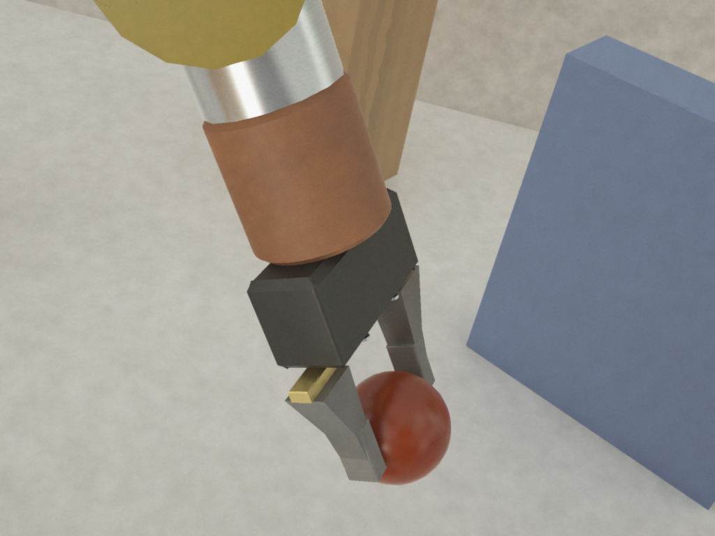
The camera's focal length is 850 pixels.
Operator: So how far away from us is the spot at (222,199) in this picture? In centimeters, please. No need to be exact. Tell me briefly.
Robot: The depth is 281 cm.
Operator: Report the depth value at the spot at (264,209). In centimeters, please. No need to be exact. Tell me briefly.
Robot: Depth: 35 cm.
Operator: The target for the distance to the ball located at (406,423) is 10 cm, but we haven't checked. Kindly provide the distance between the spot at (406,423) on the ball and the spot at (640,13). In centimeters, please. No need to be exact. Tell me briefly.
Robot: Somewhere around 317 cm.
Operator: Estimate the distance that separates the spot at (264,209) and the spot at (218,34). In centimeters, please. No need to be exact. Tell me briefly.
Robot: They're about 7 cm apart.
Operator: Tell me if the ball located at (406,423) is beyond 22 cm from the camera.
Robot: Yep
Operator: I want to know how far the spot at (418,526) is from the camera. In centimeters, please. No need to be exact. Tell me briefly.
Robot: 194 cm, roughly.
